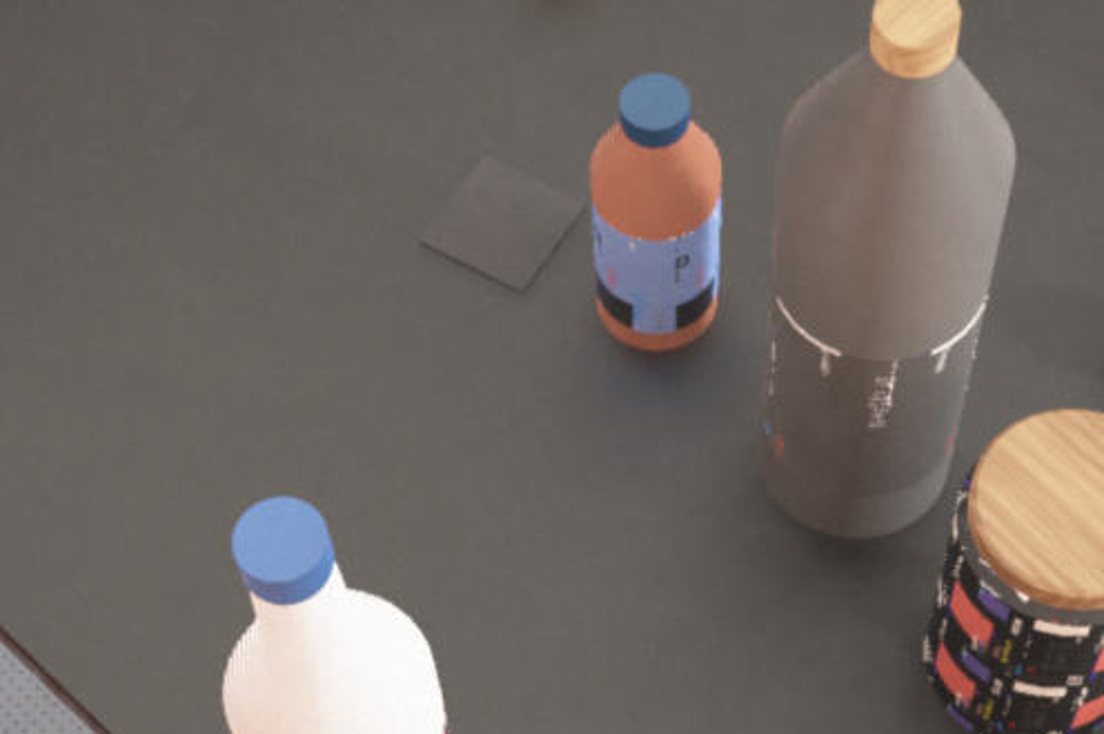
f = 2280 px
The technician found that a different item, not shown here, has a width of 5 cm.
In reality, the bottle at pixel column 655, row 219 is 6 cm wide.
